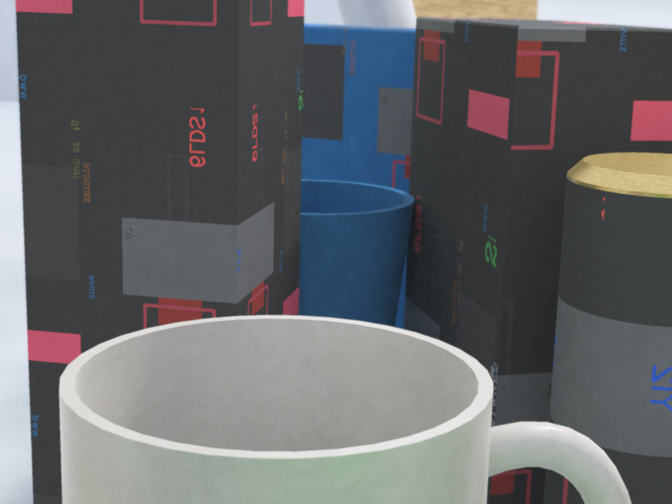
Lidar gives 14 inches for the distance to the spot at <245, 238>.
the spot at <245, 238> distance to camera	14 inches
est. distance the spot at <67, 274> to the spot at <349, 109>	9 inches
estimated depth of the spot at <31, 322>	14 inches
